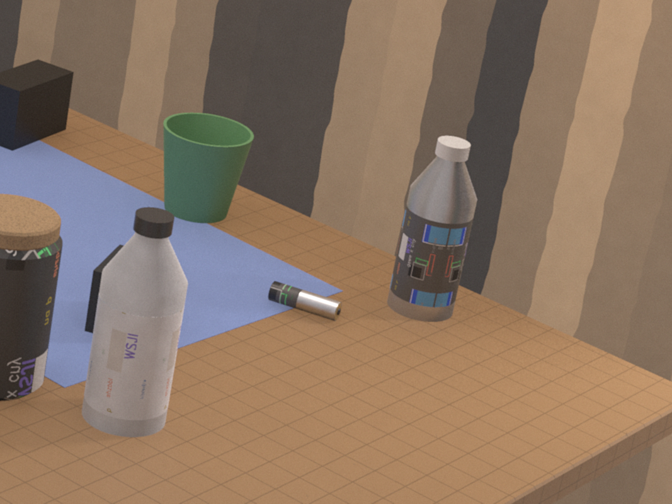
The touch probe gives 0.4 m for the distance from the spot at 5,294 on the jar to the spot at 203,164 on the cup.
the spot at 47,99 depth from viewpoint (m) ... 2
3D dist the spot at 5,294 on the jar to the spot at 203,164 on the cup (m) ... 0.4
